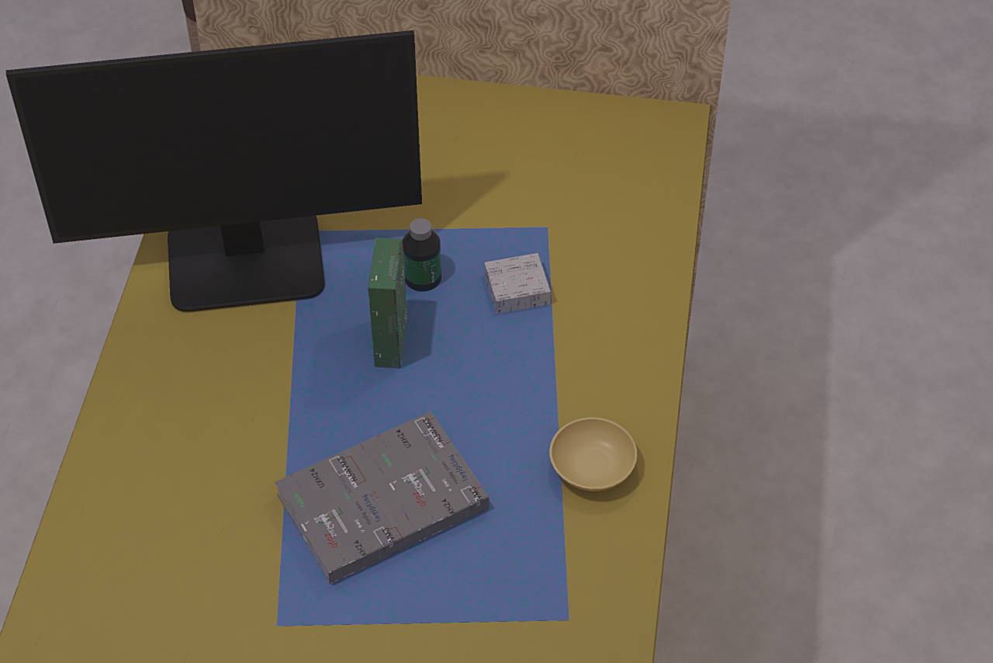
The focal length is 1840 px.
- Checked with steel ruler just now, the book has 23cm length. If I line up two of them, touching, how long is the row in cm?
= 46
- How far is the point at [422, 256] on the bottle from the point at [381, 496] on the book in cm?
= 37
